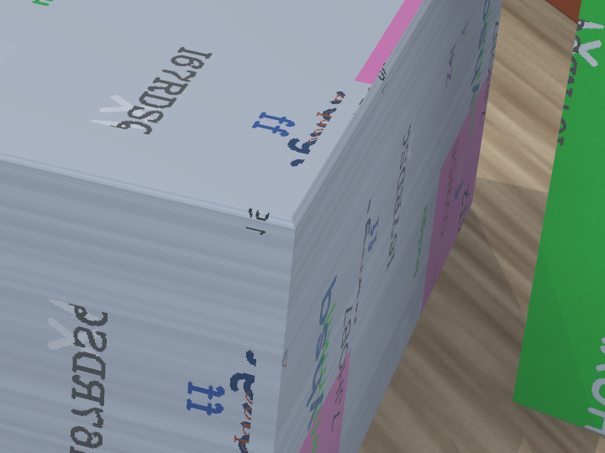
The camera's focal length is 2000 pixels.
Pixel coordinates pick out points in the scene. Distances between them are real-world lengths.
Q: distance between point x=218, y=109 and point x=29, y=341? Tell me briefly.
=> roughly 36 millimetres
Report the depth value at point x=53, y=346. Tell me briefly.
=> The depth is 243 millimetres.
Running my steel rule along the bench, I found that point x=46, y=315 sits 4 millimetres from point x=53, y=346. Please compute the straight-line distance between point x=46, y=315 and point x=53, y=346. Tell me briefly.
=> That's given as 4 millimetres.
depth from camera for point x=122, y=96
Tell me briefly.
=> The camera is 227 millimetres from point x=122, y=96.
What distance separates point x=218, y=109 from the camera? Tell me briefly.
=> 226 millimetres from the camera.
